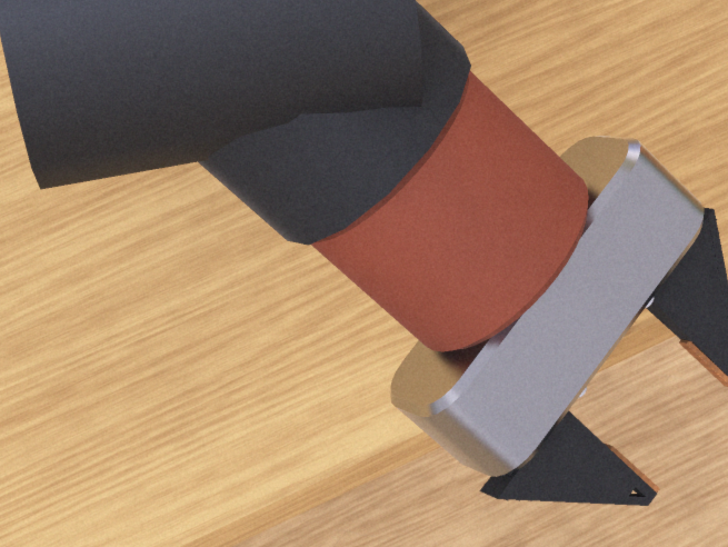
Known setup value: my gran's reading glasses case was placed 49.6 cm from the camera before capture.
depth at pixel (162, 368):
79.3 cm.
